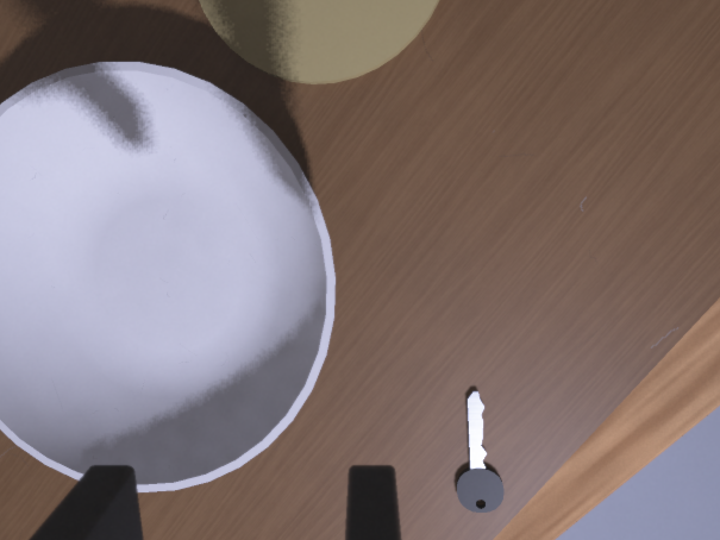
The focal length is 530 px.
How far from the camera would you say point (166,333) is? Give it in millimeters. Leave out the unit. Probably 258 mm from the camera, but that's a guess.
225
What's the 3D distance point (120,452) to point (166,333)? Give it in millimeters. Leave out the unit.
49
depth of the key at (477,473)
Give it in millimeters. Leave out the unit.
214
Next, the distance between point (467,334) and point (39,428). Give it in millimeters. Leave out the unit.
172
